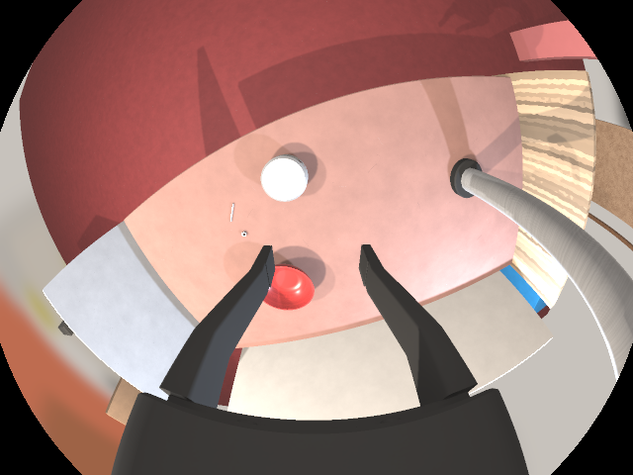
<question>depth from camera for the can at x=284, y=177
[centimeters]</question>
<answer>35.1cm</answer>
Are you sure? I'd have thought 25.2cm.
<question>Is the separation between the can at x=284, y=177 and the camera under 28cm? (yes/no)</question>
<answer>no</answer>
